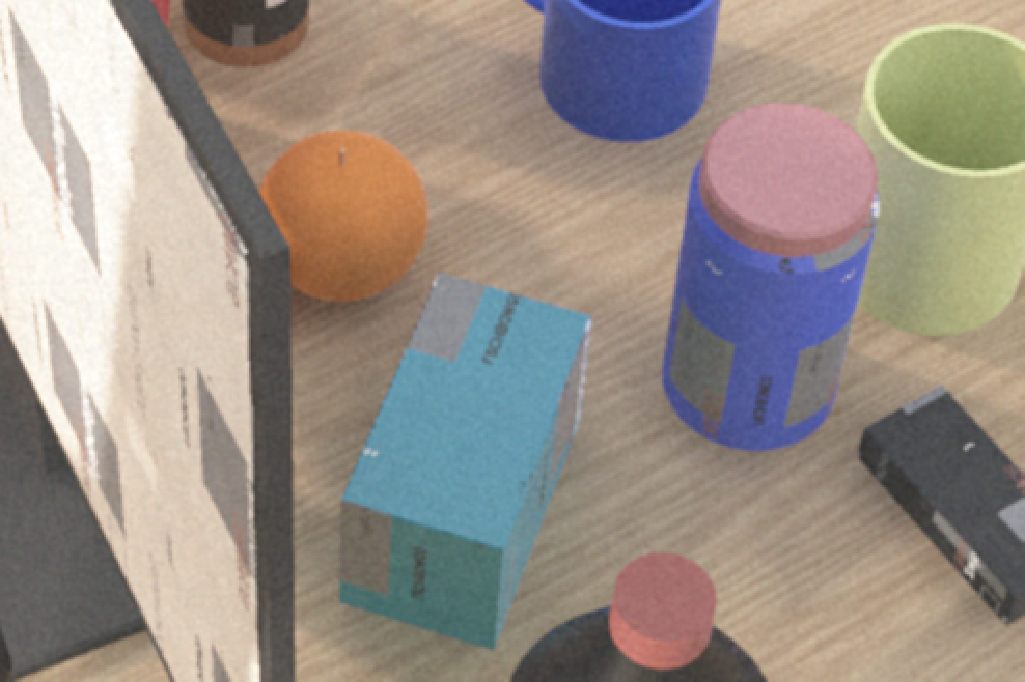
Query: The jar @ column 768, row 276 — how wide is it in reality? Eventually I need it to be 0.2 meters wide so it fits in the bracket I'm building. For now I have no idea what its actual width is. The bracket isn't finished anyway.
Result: 0.073 meters
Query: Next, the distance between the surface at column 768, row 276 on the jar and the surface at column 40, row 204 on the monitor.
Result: 0.323 meters
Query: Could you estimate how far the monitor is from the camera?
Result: 0.997 meters
